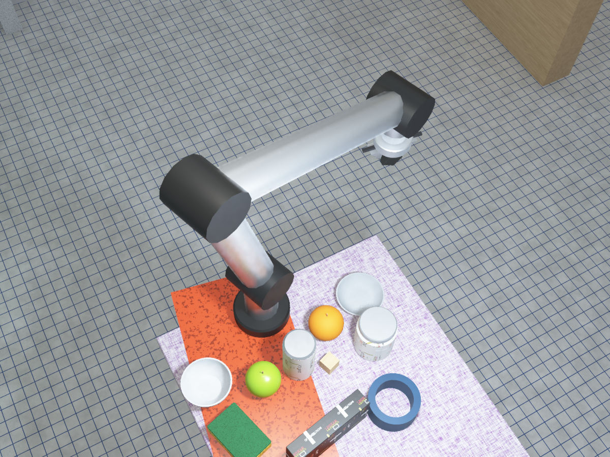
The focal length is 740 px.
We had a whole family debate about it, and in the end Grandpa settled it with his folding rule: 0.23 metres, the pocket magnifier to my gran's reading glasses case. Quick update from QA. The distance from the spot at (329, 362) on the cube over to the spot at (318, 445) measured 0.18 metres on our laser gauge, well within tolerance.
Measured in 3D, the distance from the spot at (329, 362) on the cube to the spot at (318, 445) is 0.18 metres.
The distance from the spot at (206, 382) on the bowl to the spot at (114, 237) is 1.19 metres.
